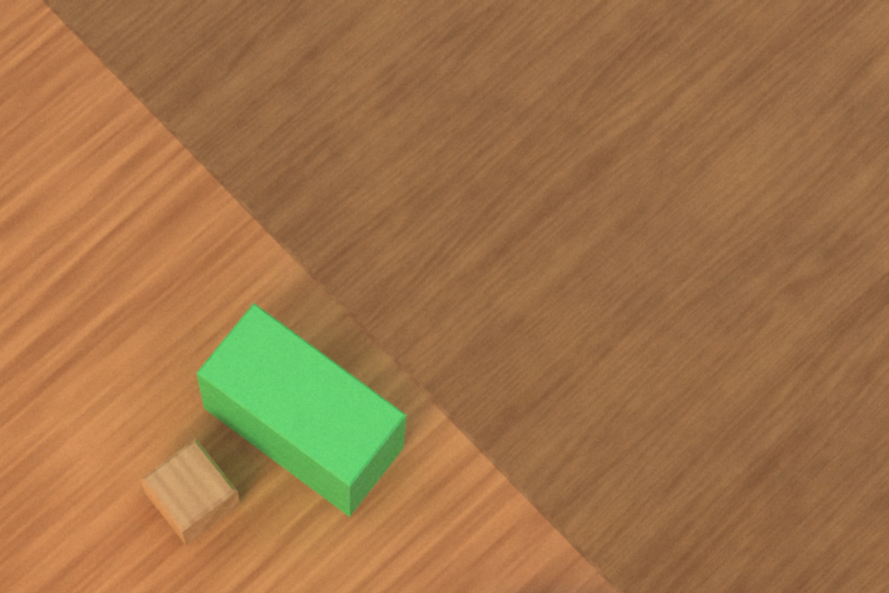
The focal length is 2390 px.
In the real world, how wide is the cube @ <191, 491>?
0.024 metres
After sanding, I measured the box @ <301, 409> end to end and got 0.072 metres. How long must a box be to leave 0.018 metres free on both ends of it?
0.108 metres
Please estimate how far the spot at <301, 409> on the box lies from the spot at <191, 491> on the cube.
0.049 metres
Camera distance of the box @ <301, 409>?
0.791 metres
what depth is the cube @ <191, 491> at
0.805 metres
